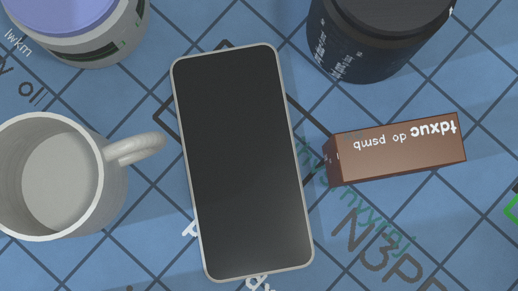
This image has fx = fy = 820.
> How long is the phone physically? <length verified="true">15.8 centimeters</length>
15.8 centimeters
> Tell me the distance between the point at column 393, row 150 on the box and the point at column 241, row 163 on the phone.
12.3 centimeters
